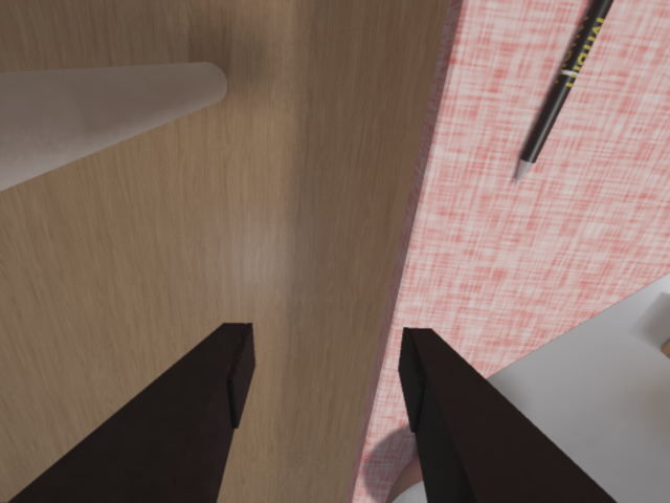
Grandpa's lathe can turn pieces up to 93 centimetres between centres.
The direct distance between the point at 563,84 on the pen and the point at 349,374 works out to 127 centimetres.
